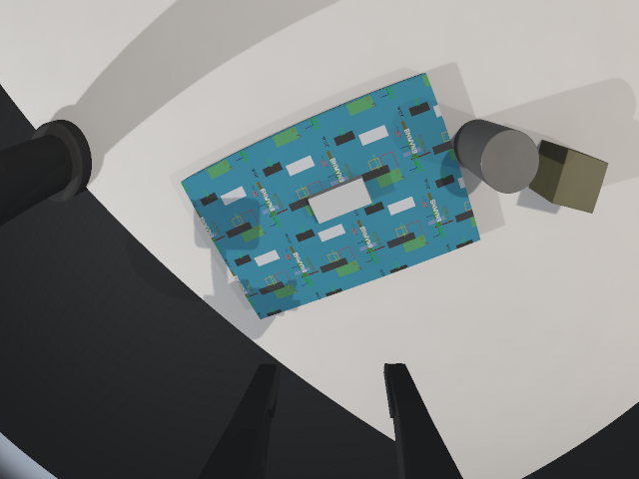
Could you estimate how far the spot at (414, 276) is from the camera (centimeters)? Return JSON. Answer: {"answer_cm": 36.9}
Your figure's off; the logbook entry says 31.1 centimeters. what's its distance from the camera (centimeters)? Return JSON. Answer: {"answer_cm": 31.1}
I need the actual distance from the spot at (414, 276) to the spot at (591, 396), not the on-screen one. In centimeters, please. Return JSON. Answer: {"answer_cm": 33.7}
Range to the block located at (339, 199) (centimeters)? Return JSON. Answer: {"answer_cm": 26.3}
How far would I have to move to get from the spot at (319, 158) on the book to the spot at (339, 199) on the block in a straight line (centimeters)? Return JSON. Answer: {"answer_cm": 3.3}
